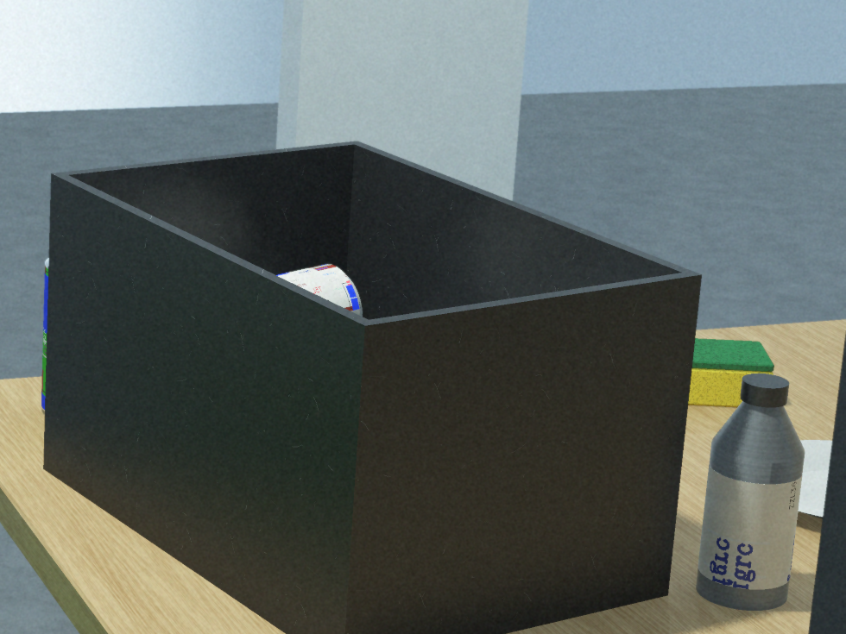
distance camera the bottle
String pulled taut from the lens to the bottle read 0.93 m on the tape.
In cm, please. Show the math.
Depth ≈ 93.0 cm (from the question)
So the depth is 93.0 cm.
